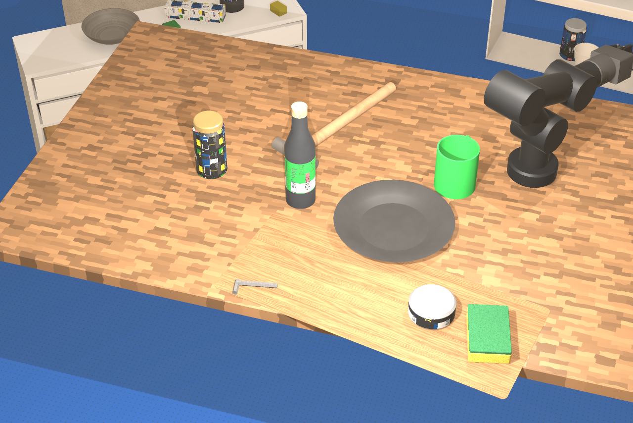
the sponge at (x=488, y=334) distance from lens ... 2 metres.
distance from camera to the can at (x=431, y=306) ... 2.04 metres.
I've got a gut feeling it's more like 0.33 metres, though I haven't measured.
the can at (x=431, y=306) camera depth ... 2.04 metres.
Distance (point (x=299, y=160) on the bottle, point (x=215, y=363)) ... 1.07 metres.
